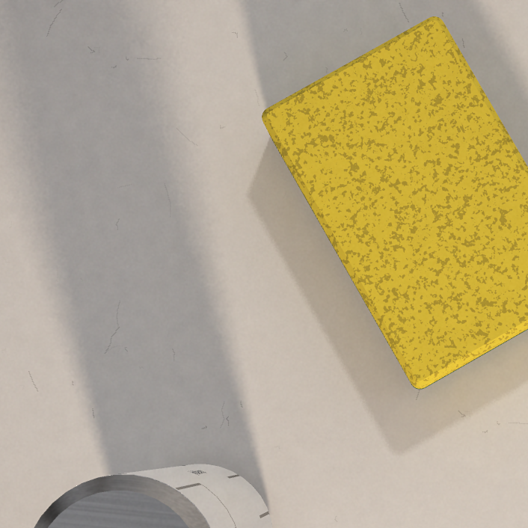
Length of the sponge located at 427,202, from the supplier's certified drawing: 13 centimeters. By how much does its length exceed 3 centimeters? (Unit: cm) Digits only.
10
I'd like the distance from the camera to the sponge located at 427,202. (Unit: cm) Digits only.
54
